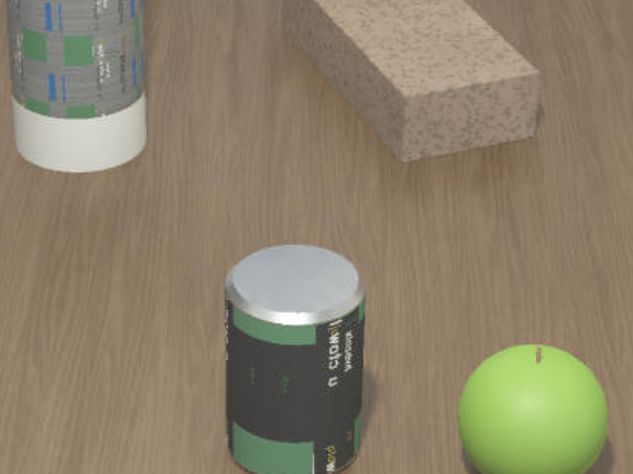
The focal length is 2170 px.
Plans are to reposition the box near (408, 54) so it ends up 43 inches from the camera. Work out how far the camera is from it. 58.4 inches
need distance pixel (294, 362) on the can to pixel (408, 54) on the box 16.3 inches
